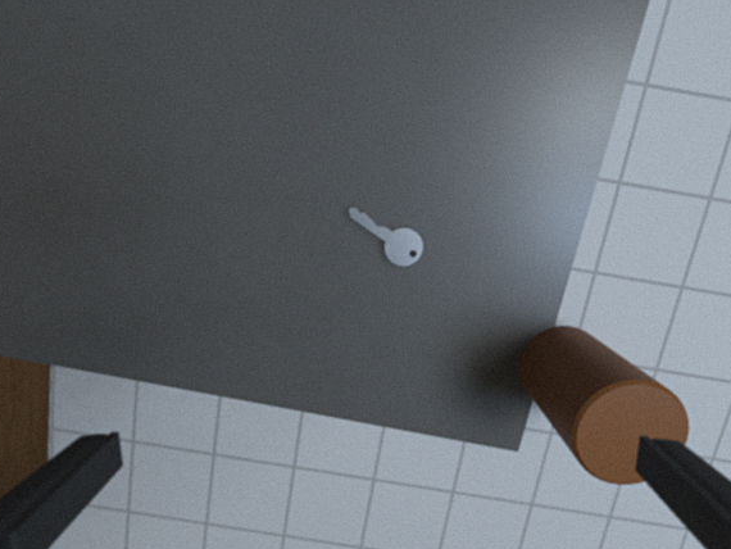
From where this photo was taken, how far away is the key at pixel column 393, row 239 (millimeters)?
Around 225 millimetres.
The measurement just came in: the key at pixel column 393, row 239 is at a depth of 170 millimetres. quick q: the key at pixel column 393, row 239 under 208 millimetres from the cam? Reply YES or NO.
YES.
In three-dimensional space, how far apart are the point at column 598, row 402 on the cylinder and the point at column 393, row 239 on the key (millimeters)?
Around 91 millimetres.
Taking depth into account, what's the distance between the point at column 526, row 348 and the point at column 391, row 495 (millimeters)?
Around 94 millimetres.
